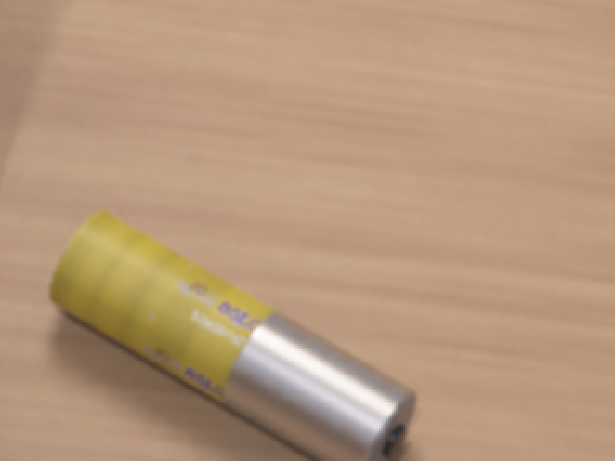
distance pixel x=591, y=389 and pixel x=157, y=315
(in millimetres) Pixel x=591, y=389 and pixel x=157, y=315 are 60 millimeters apart.
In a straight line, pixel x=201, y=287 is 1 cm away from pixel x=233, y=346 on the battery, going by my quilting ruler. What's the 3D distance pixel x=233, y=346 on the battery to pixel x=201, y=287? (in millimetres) Between pixel x=233, y=346 on the battery and pixel x=201, y=287, the distance is 10 millimeters.
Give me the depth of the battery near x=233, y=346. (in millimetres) Along the camera's viewing axis, the battery near x=233, y=346 is 654 millimeters out.
